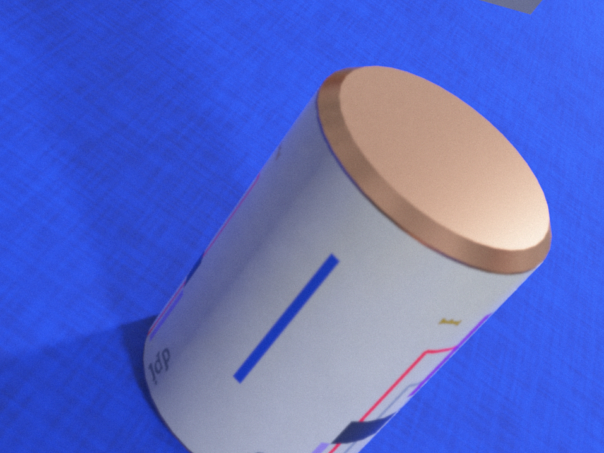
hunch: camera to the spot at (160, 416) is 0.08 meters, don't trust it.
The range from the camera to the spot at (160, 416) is 0.31 meters.
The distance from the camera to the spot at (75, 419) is 0.3 meters.
